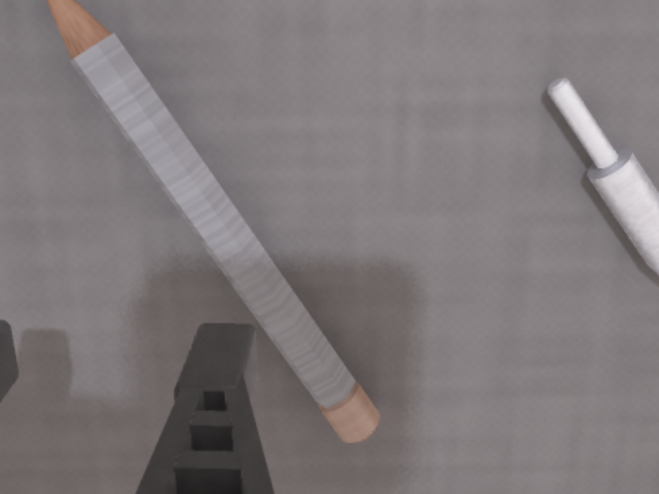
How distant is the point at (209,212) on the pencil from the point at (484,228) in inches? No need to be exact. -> 2 in.
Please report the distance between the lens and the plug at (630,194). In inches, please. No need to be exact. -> 5 in.
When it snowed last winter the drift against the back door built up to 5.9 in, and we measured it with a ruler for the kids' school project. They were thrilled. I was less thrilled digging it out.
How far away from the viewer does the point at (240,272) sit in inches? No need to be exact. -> 6 in.
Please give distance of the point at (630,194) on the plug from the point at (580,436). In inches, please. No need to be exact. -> 2 in.
